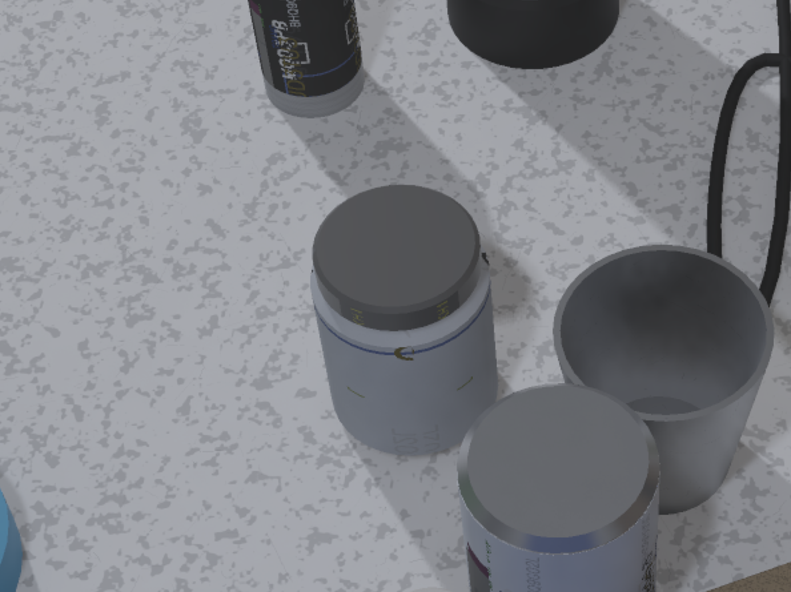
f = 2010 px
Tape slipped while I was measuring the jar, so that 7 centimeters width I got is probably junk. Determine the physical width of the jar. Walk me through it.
Depth: about 80.7 cm
Endpoints: (319, 326), (491, 313)
Apparent size = sqrt((491 - 319)^2 + (326 - 313)^2) = 172 px
Actual size = depth * apparent size / focal length = 80.7 * 172 / 2010 = 6.9 cm
